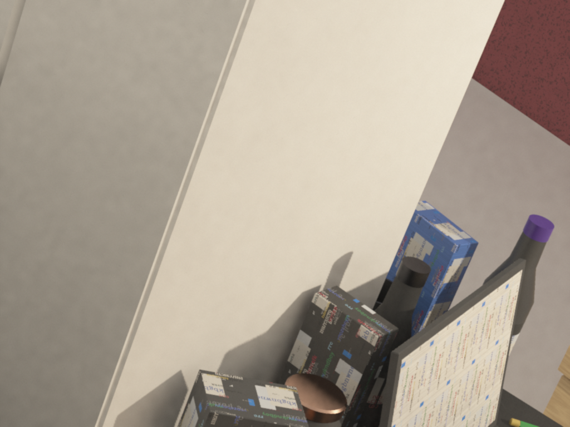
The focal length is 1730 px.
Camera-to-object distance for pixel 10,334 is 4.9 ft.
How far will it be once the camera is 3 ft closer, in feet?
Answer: 1.9 ft
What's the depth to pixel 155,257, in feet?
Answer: 4.5 ft
